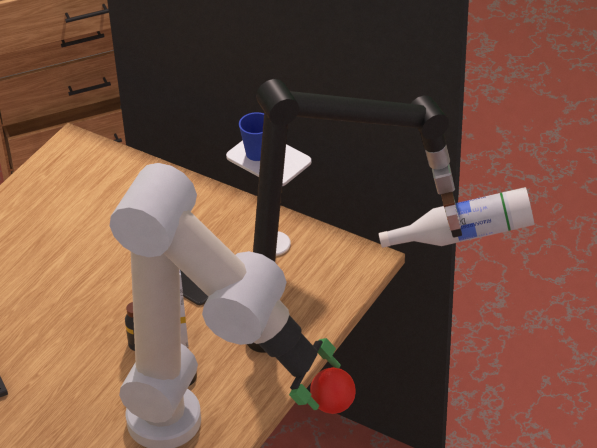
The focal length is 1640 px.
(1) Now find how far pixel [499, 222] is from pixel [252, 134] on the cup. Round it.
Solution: 0.5 meters
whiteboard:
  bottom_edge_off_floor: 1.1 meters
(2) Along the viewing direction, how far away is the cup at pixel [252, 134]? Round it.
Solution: 3.2 meters
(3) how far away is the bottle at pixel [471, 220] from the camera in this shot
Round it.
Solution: 3.2 meters
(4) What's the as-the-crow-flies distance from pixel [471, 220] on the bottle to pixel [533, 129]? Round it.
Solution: 1.9 meters
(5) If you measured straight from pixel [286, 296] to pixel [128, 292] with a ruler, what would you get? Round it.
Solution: 0.3 meters
